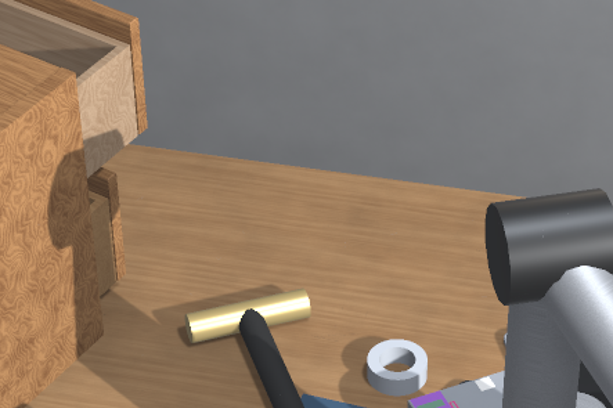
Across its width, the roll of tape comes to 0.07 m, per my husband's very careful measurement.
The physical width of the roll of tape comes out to 0.07 m.
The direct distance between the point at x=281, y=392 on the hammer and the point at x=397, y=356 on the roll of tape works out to 0.16 m.
